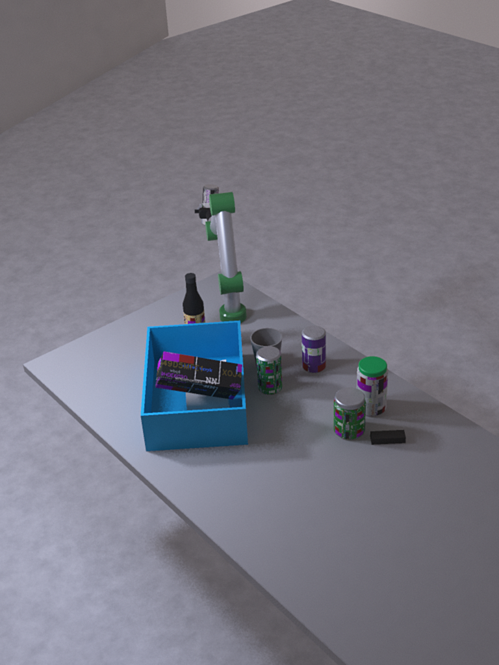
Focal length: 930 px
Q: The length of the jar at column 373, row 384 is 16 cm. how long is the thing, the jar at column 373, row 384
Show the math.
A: True size = 16.0 cm (as stated)
Answer: 16.0 cm
